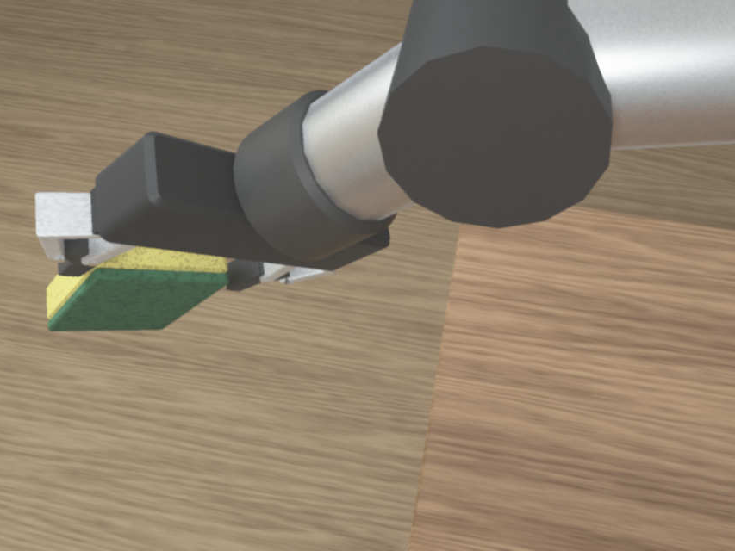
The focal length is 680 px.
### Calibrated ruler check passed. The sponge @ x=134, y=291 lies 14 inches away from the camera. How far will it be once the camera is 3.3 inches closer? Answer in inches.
10.7 inches

